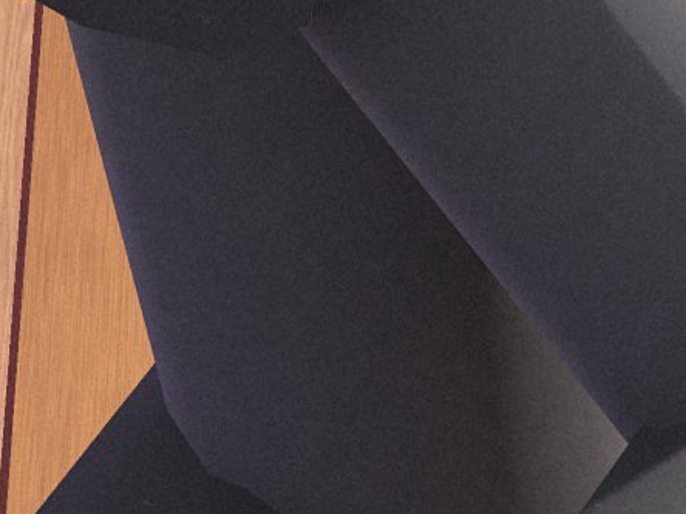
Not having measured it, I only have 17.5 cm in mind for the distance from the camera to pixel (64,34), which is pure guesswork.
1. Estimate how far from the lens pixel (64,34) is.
around 86.7 cm
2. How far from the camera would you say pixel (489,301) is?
around 60.3 cm
